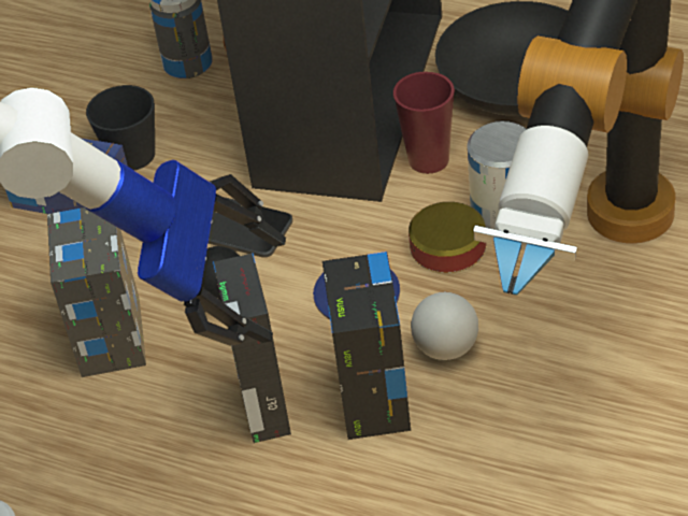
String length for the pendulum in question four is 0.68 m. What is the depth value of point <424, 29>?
about 2.09 m
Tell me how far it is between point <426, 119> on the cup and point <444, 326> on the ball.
about 0.29 m
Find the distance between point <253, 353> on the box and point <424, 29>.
about 0.68 m
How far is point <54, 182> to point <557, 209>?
about 0.43 m
